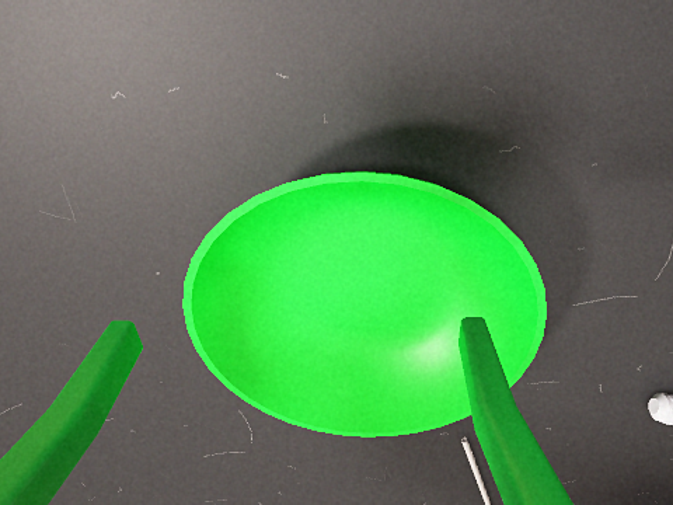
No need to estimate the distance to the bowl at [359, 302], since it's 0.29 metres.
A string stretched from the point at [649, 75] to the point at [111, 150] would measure 0.249 metres.
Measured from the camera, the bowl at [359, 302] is 0.29 metres away.
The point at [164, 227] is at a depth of 0.277 metres.
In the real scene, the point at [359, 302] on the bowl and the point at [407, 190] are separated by 0.09 metres, point to point.
